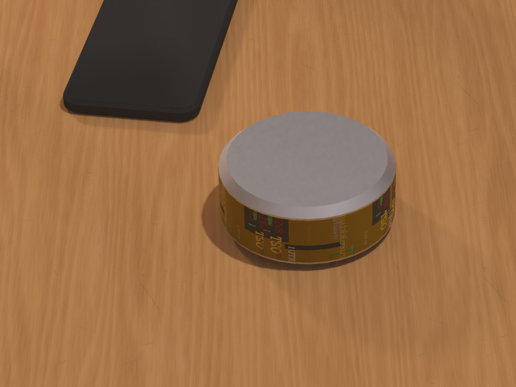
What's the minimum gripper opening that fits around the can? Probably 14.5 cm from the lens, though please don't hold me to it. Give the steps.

Depth ≈ 98.7 cm
Opposite edges: (219, 188), (395, 188)
Span in pixels = 395 − 219 = 176 px
Focal length ≈ 2090 px
Real span = depth × span in pixels ÷ focal length = 98.7 × 176 ÷ 2090 = 8.3 cm
